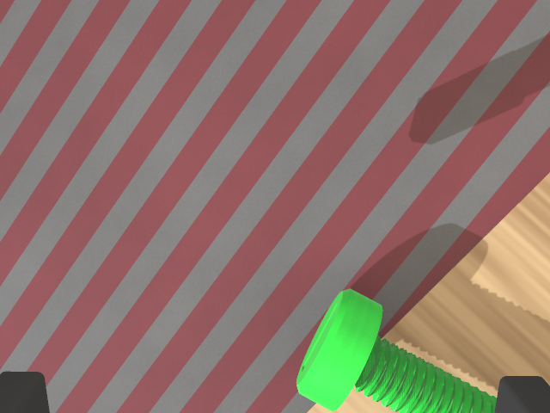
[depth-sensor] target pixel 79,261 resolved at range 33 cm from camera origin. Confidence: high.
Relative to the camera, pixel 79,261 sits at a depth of 33 cm.
